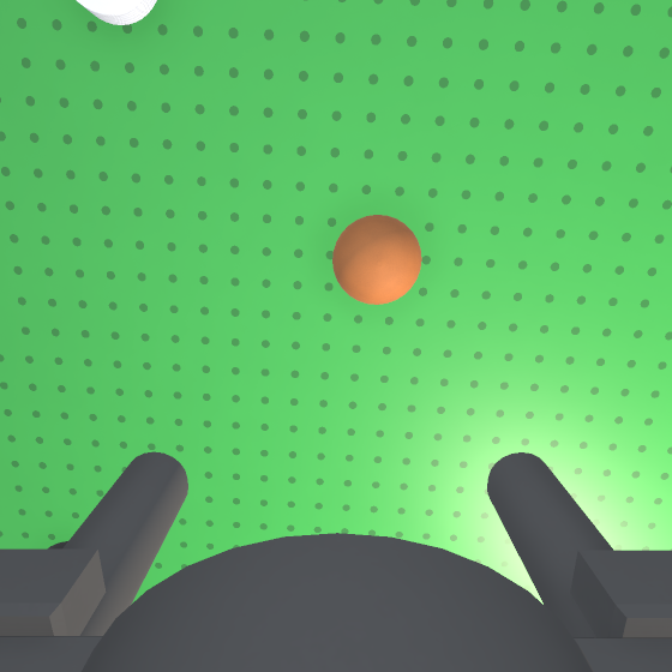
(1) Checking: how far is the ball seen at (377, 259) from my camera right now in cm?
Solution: around 31.7 centimetres
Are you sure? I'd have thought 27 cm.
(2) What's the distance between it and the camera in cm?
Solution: around 31.7 centimetres
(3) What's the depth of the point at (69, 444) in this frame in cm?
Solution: around 43.7 centimetres
